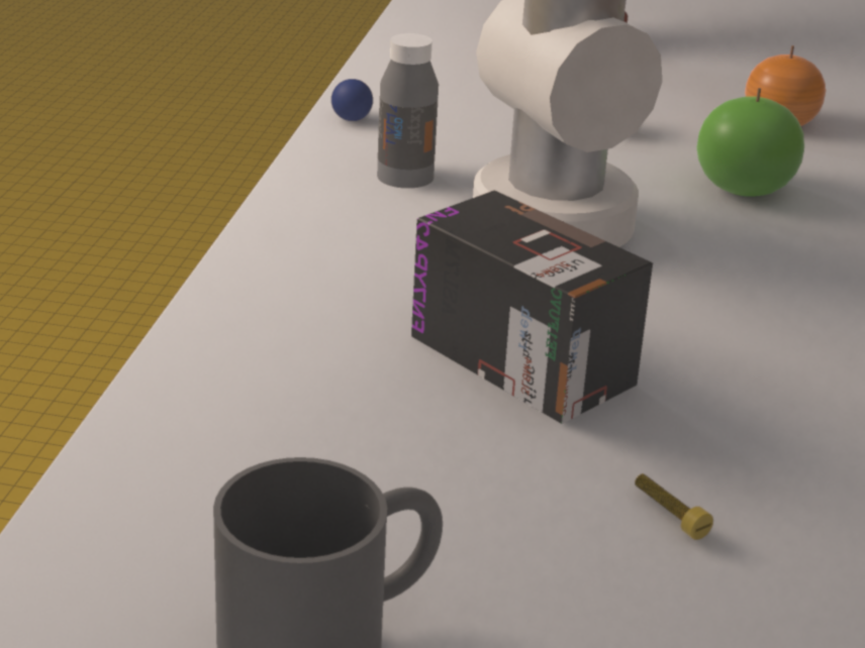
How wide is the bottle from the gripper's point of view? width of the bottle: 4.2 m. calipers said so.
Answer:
That 4.2 m doesn't fit this picture. I'd estimate 4.2 centimetres.
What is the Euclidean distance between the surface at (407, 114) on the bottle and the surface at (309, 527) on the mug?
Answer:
About 47 centimetres.
